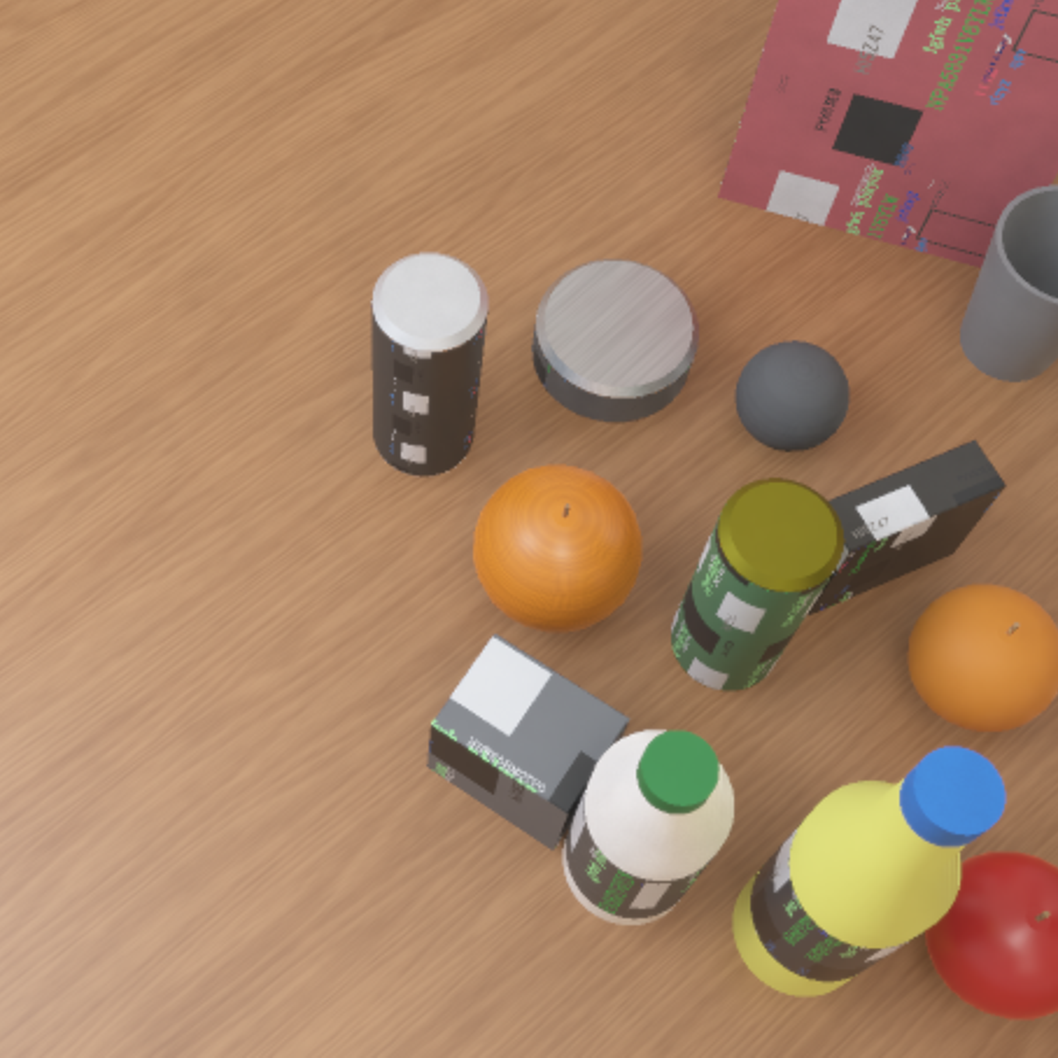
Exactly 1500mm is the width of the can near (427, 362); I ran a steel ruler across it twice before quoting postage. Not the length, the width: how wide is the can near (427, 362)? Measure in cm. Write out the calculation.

1500mm can't be right, so I'll go by the picture.
Distance from the camera ≈ 76.6 cm
Opposite edges: (374, 364), (481, 364)
Size in the image = 481 - 374 = 107 px
Focal length ≈ 1640 px
Physical size = distance from the camera × size in the image / focal length = 76.6 × 107 / 1640 = 5.0 cm
